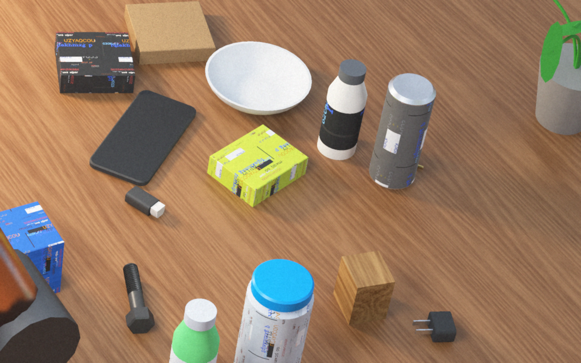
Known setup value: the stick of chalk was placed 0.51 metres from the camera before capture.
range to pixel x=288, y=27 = 2.31 metres
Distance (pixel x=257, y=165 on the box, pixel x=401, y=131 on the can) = 0.16 metres
